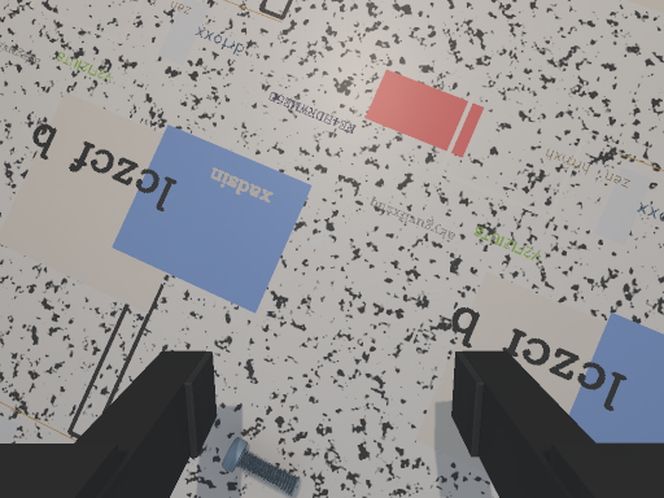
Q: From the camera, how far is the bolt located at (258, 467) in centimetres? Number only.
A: 15.8
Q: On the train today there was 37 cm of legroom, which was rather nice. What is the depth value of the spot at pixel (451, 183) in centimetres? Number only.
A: 16.9
